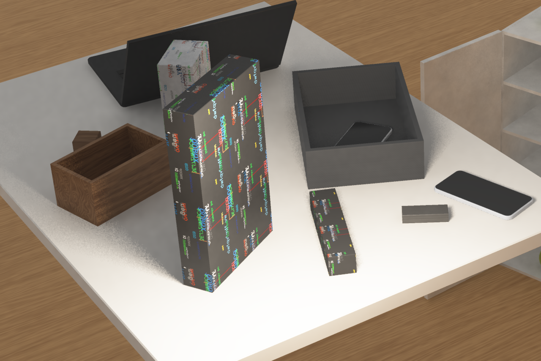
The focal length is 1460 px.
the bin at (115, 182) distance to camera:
2.43 m
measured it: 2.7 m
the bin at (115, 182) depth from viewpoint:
2.7 m
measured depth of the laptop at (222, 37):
3.01 m
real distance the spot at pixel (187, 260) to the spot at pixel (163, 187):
0.34 m
